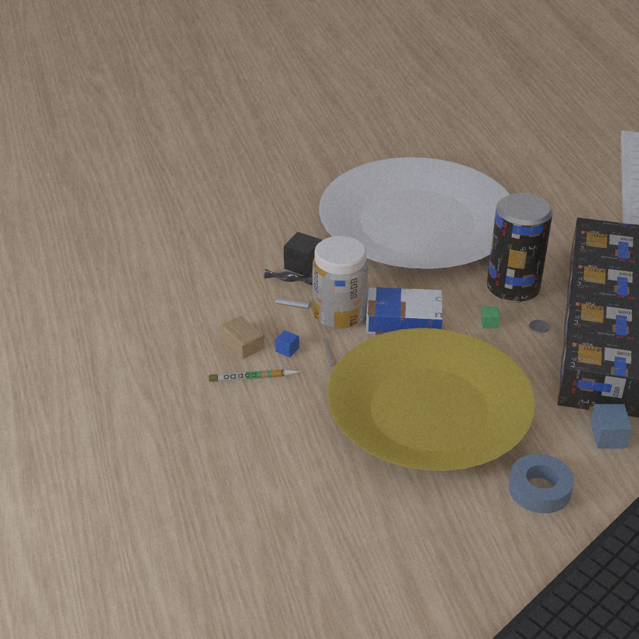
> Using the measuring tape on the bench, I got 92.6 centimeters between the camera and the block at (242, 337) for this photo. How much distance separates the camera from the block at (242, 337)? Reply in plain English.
It's 92.6 centimeters.
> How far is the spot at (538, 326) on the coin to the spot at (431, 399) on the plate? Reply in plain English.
It comes to 13.5 centimeters.
